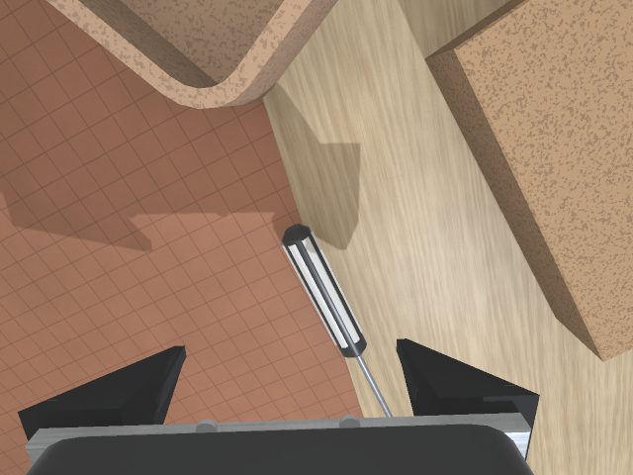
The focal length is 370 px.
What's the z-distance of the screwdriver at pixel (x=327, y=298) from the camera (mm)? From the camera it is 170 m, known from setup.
It looks closer to 167 mm, so I'd double-check that 170 m.

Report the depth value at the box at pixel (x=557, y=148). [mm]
123 mm

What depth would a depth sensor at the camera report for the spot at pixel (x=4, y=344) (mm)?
194 mm

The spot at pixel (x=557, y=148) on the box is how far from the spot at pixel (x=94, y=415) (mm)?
157 mm

